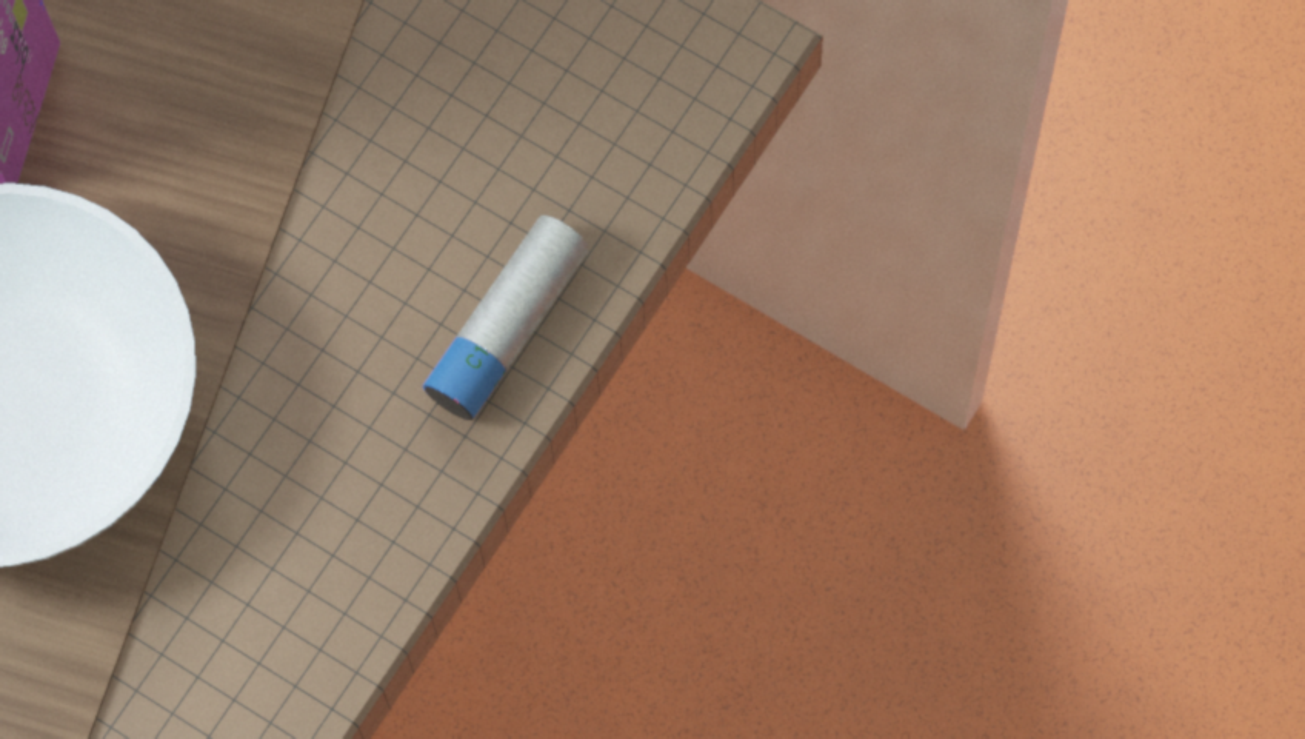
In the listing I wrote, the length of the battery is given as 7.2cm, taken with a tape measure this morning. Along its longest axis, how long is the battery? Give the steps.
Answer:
Real span = 7.2 cm (from the question)
So the length is 7.2 cm.
